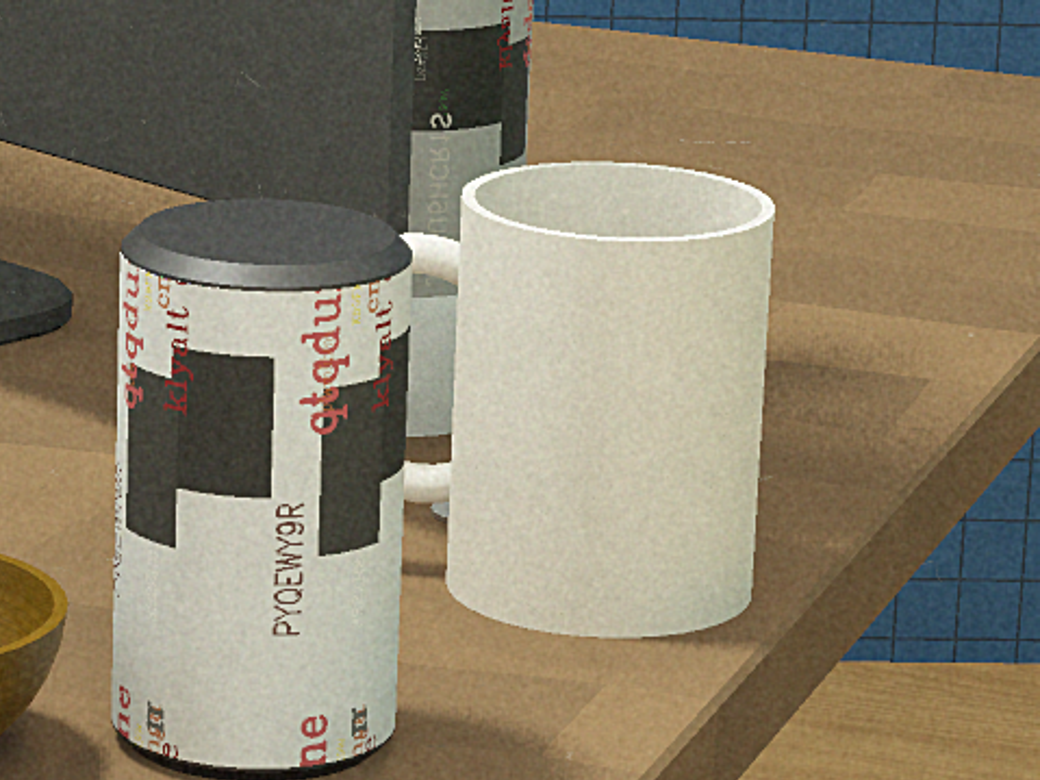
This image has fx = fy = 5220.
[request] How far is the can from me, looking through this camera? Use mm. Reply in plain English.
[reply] Somewhere near 1163 millimeters.
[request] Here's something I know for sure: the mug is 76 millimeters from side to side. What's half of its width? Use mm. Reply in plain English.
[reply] That would be 38 millimeters.
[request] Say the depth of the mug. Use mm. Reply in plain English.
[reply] That's 1272 millimeters.
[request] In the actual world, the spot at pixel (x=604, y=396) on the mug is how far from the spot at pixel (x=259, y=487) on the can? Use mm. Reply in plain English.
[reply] I get 139 millimeters.
